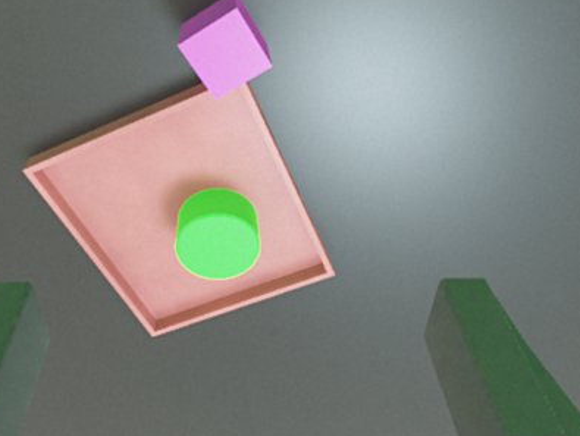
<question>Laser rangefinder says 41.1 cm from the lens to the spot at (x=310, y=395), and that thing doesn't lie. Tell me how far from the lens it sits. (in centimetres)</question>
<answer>41.1 cm</answer>
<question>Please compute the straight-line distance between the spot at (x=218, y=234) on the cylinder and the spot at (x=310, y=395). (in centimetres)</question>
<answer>18.4 cm</answer>
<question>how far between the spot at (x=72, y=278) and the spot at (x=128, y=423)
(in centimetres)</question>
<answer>14.7 cm</answer>
